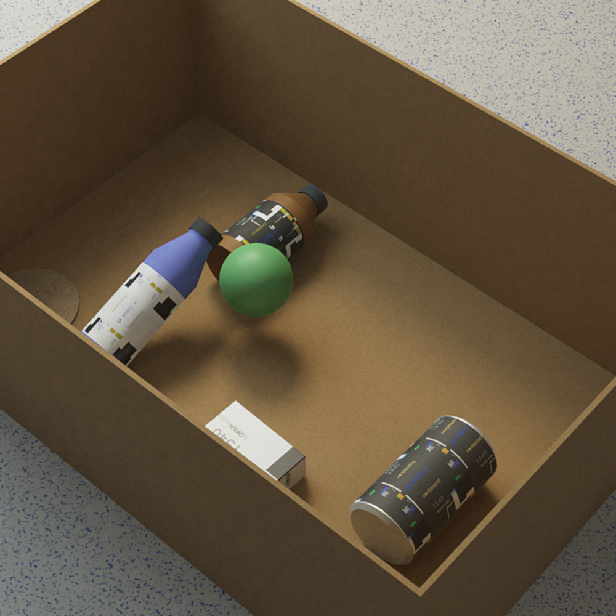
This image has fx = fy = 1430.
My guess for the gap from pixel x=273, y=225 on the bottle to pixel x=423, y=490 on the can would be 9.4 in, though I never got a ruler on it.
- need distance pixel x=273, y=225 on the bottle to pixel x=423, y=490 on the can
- 12.7 in
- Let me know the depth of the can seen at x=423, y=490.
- 45.4 in
